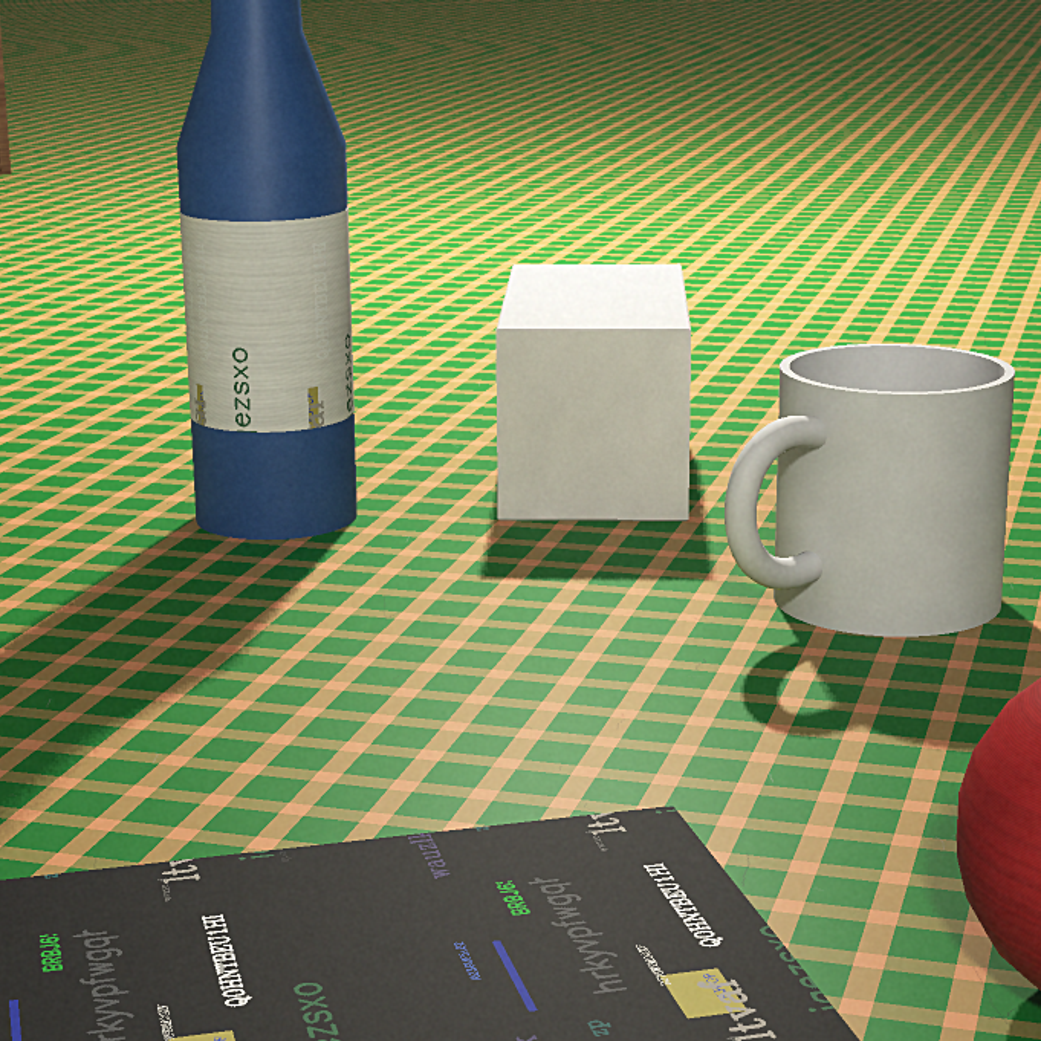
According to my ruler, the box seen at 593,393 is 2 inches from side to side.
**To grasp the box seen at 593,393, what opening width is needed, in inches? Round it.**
2 inches

